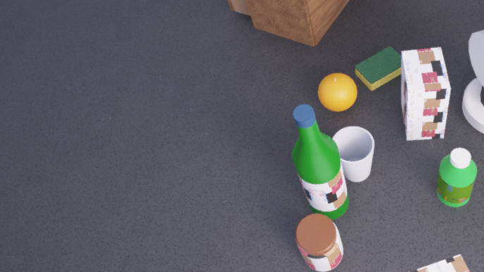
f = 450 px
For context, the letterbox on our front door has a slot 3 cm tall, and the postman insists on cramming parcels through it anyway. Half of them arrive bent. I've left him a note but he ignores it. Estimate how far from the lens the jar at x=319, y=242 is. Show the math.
Actual span: about 10.4 cm
Endpoints: (309, 214), (328, 270)
Span in the image = sqrt((328 - 309)^2 + (270 - 214)^2) = 59 px
Distance = focal length * actual span / span in the image = 450 * 10.4 / 59 = 79.3 cm
